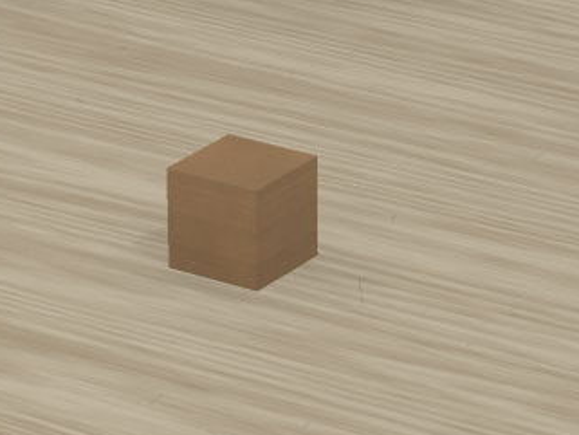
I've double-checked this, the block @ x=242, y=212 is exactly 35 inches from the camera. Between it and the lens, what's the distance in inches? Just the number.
35
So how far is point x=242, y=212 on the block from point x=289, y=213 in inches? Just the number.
0.5
